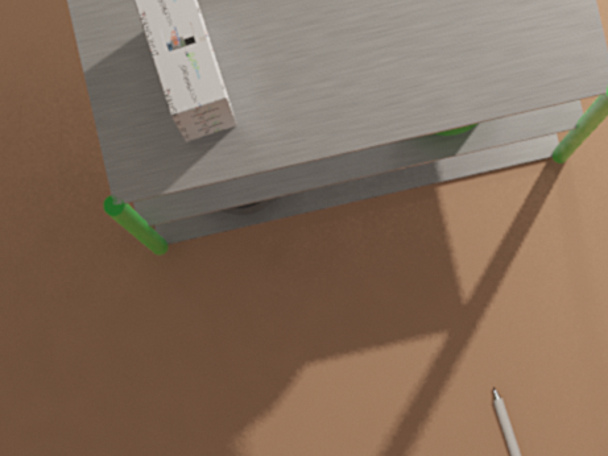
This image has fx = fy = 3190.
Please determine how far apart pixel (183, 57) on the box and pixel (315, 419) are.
Approx. 0.87 m
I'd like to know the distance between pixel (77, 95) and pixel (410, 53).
Approx. 0.68 m
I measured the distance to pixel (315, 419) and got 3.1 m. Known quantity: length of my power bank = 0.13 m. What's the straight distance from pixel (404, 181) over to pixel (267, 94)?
Approx. 0.64 m
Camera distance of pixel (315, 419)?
3.1 m
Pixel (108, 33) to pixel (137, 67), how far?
Approx. 0.04 m
